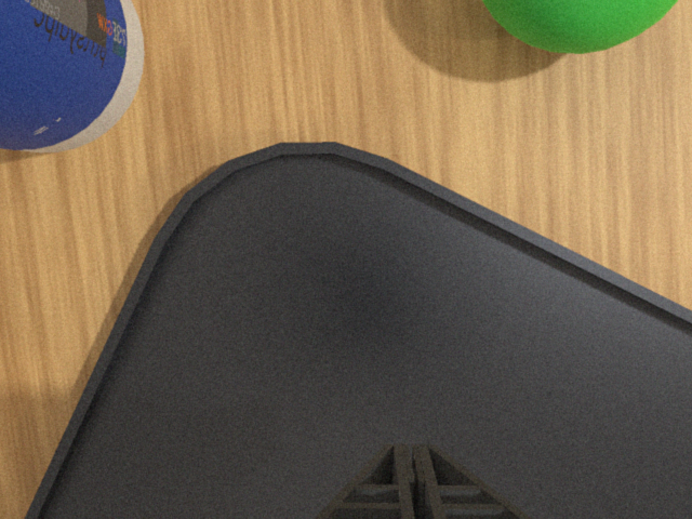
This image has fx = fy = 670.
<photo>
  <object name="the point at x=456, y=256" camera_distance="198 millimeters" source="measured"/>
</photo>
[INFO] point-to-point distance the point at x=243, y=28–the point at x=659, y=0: 111 millimeters
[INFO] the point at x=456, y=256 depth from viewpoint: 198 millimeters
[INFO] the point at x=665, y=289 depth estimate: 202 millimeters
